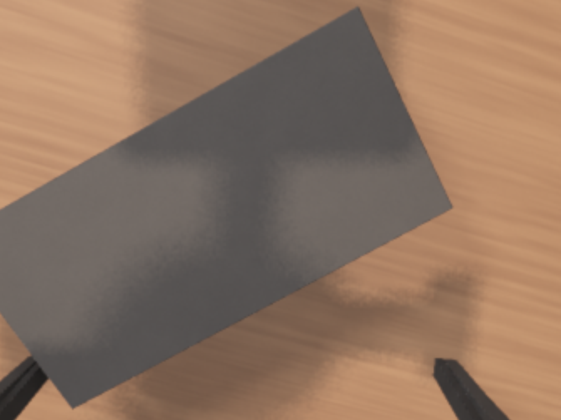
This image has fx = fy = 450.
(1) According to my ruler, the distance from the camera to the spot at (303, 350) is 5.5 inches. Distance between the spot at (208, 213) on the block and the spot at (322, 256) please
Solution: I get 1.1 inches.
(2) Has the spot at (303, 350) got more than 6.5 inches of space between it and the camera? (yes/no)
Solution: no
